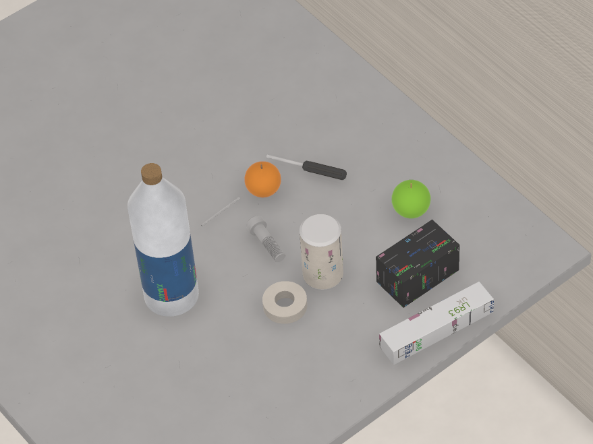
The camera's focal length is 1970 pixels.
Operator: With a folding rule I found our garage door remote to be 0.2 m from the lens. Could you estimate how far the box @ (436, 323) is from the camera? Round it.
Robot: about 3.1 m
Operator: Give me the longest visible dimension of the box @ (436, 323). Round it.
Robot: about 0.2 m
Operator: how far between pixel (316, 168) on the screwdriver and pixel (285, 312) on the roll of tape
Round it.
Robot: about 0.3 m
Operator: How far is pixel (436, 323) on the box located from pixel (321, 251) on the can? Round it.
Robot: about 0.2 m
